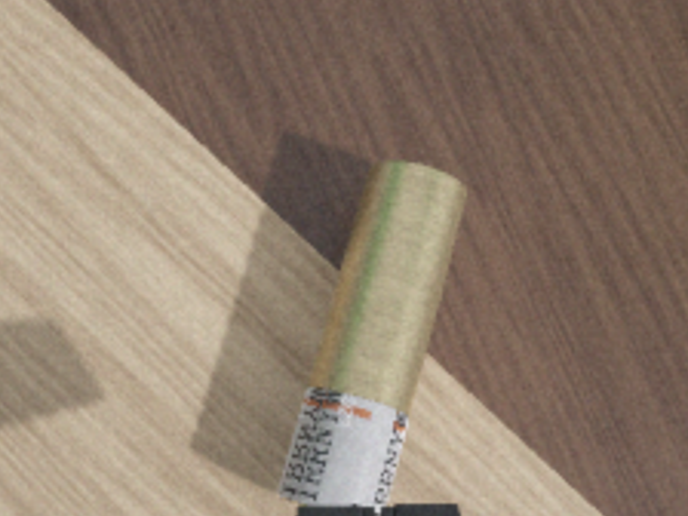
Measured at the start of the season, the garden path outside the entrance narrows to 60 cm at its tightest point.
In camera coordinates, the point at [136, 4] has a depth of 23.9 cm.
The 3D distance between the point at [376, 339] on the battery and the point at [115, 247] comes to 6.1 cm.
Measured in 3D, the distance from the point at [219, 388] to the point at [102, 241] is 4 cm.
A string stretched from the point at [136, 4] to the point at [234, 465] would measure 10.4 cm.
